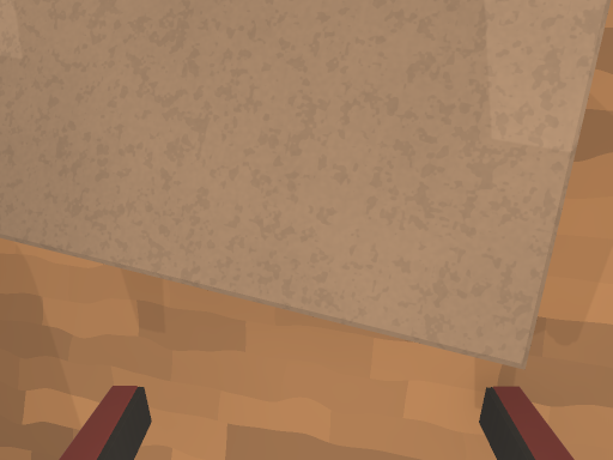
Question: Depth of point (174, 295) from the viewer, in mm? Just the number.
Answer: 132

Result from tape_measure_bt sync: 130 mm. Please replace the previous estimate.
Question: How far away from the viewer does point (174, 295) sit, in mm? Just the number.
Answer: 130

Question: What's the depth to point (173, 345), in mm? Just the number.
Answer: 130

